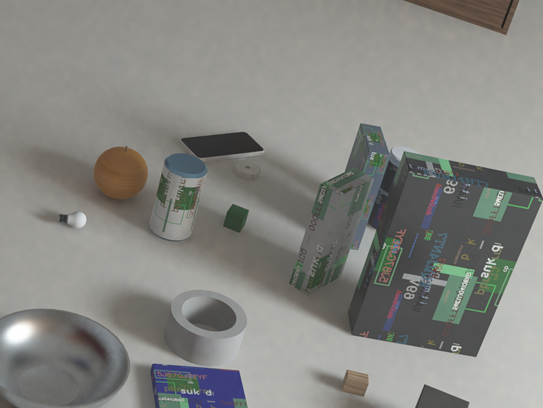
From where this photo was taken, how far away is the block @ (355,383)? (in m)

1.73 meters

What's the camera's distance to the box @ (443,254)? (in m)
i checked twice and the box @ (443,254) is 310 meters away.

310 meters can't be right. It looks like about 1.79 meters.

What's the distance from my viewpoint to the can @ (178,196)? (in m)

1.9 meters

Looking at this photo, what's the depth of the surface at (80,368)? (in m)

1.64 meters

